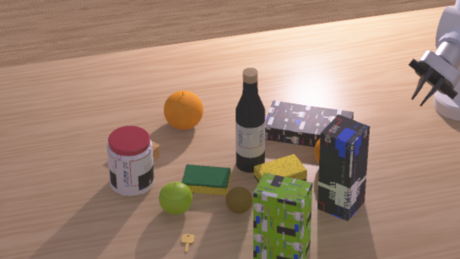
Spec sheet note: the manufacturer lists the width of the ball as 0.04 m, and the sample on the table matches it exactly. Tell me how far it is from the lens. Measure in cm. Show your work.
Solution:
Real size = 4.0 cm (as stated)
Edges: (229, 209), (248, 190)
Apparent size = √((248 − 229)² + (209 − 190)²) = 27 px
Focal length ≈ 1410 px
Distance = focal length × real size ÷ apparent size = 1410 × 4.0 ÷ 27 = 208.9 cm
